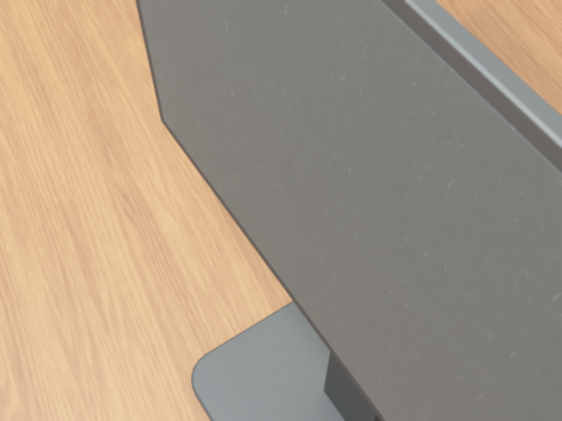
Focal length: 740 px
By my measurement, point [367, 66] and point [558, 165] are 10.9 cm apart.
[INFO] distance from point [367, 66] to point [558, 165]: 10.9 cm.
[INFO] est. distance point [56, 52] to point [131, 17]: 12 cm.
